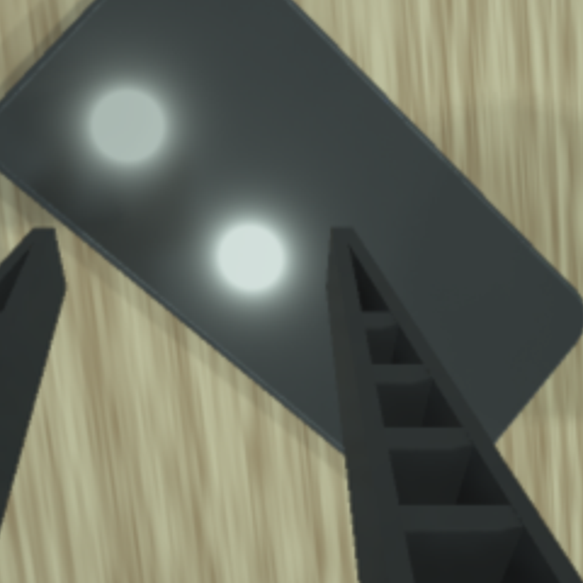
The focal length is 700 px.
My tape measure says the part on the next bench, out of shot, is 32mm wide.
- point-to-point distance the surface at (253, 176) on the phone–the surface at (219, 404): 62mm
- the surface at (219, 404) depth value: 190mm
